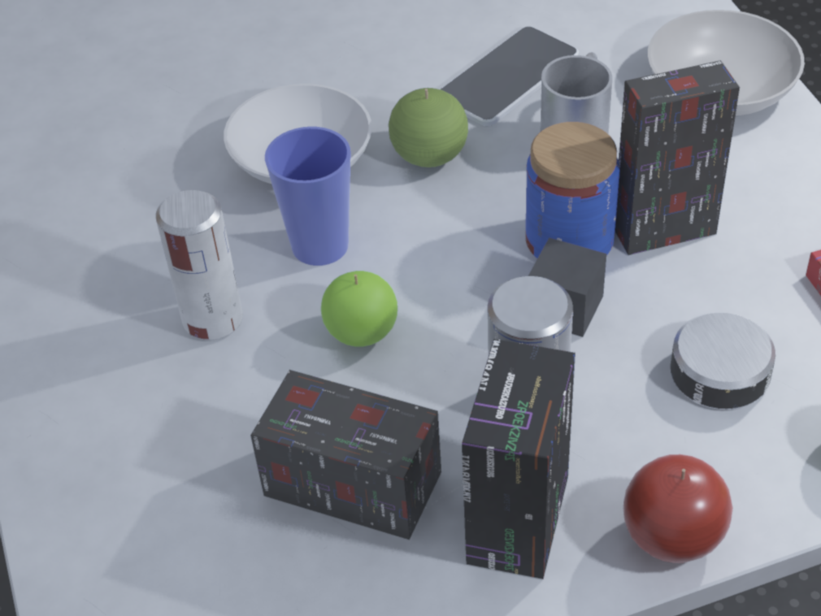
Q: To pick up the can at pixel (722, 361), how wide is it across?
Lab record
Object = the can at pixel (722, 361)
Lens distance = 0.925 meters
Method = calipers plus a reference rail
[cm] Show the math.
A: Distance from the camera ≈ 92.5 cm (from the question)
Endpoints: (672, 351), (772, 371)
Size in the image = √((772 - 672)² + (371 - 351)²) = 102 px
Focal length ≈ 1410 px
Real size = distance from the camera · size in the image / focal length = 92.5 · 102 / 1410 = 6.7 cm
